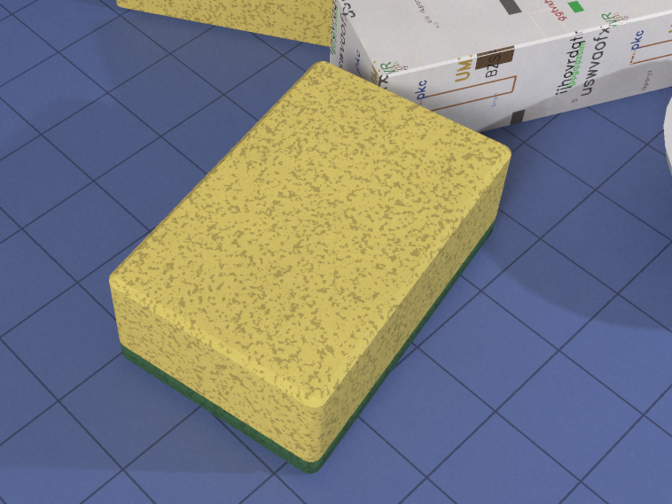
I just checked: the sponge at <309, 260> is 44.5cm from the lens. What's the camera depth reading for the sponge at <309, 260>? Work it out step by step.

Depth ≈ 44.5 cm (from the question)
So the depth is 44.5 cm.
